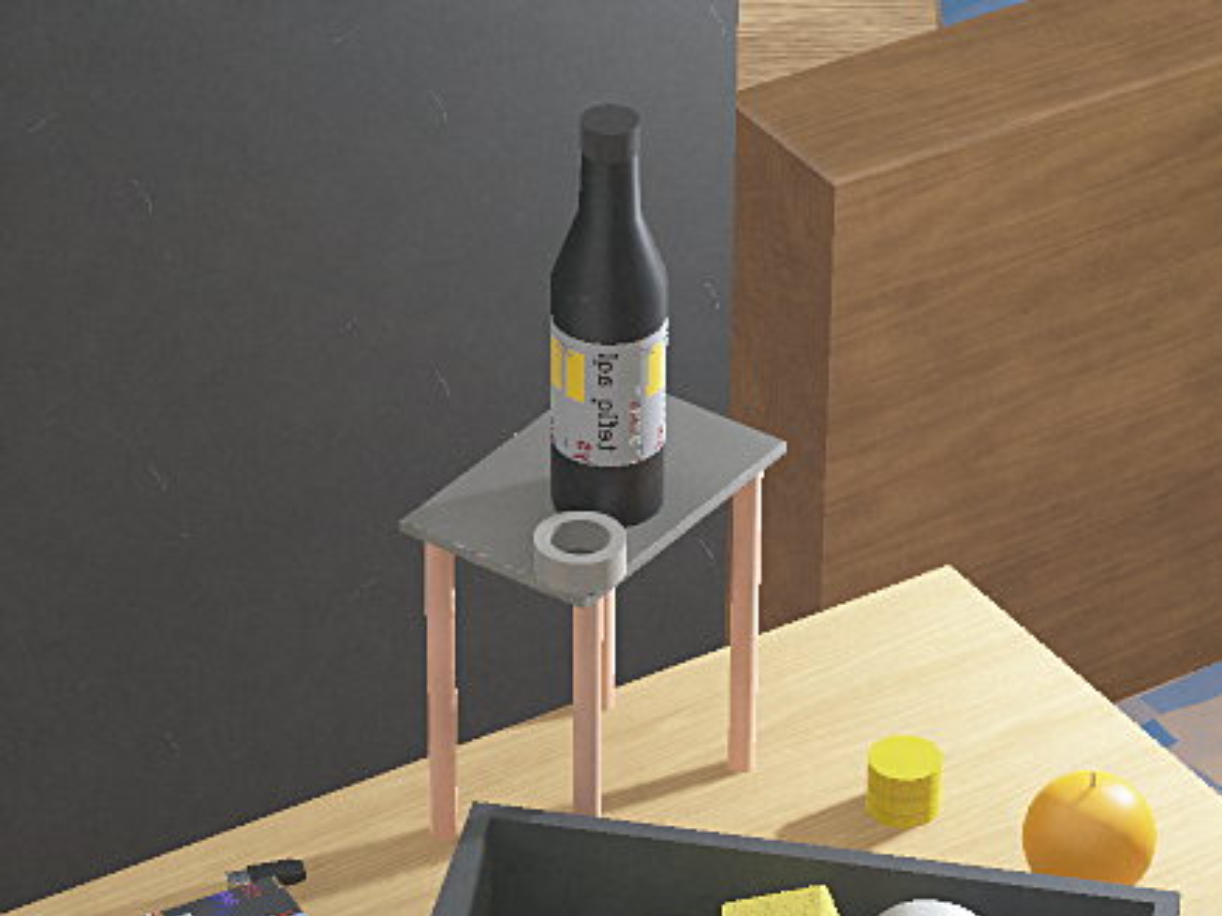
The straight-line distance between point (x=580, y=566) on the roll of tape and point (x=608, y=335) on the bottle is 0.12 meters.
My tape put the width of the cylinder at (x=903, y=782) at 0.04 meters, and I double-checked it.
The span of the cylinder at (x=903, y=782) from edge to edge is 0.04 meters.
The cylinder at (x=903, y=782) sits 3.06 meters from the camera.
